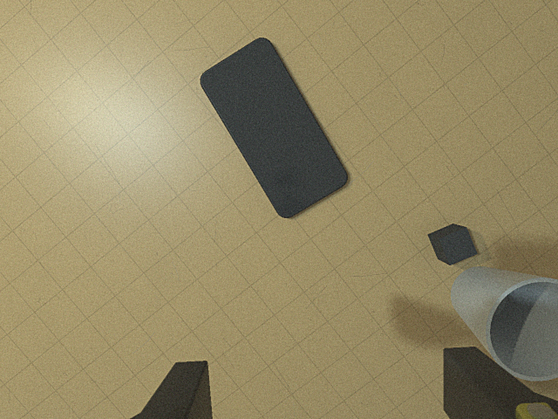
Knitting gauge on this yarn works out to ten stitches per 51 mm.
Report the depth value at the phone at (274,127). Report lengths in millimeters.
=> 314 mm
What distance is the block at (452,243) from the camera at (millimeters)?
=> 303 mm
